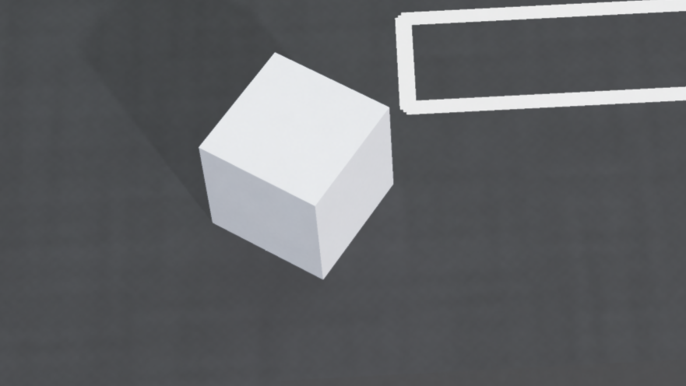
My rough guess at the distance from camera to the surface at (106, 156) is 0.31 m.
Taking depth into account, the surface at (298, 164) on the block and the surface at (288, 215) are 0.012 m apart.
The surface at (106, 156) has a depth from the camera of 0.5 m.
